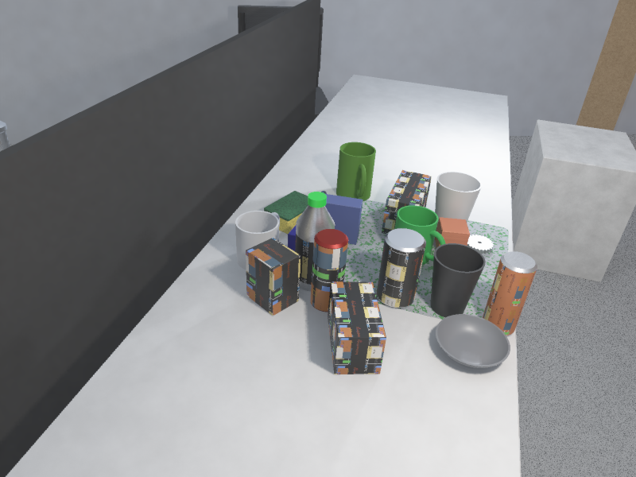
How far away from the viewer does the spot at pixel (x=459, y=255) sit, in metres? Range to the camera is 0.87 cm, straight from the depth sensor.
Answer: I think there's been a mix-up: it looks like 0.868 metres, not 0.87 cm.
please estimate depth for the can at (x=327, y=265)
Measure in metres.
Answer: 0.802 metres
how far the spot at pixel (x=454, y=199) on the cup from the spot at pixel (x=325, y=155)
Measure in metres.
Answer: 0.45 metres
